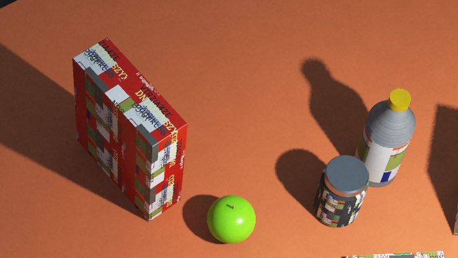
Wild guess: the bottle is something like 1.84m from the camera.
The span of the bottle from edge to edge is 0.07m.
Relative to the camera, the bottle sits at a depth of 1.7m.
